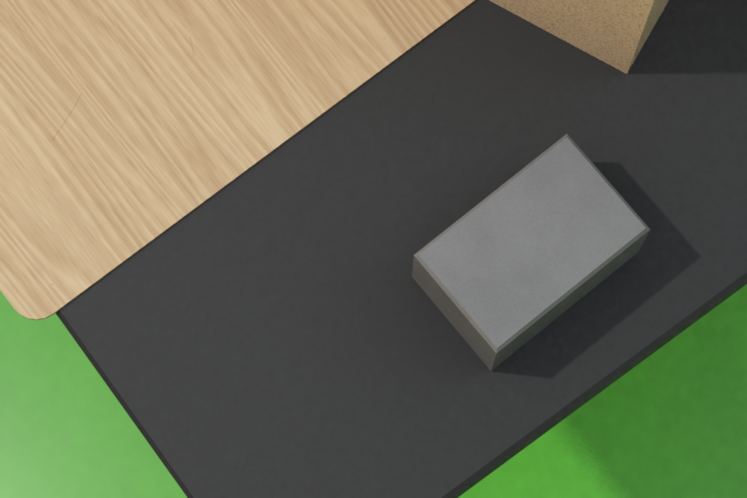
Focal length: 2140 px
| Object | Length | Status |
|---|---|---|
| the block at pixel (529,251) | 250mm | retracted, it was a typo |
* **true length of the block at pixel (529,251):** 84mm.
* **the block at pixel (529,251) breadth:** 56mm.
